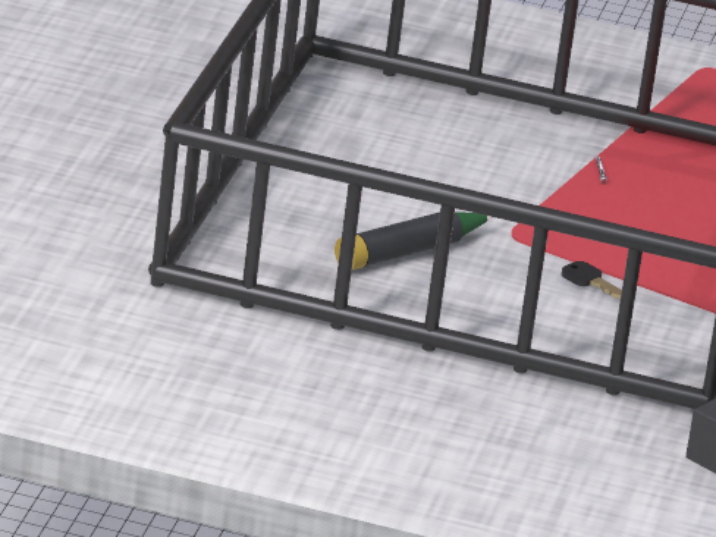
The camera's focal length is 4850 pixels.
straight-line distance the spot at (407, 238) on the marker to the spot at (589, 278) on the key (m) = 0.1
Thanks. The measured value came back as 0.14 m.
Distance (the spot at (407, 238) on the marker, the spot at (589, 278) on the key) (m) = 0.14
